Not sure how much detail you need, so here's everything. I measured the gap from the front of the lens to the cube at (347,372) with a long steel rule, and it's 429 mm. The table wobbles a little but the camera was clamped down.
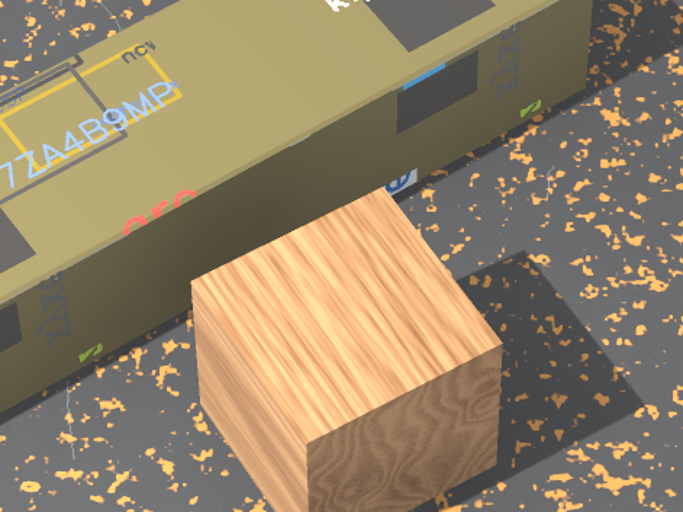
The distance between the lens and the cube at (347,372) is 429 mm.
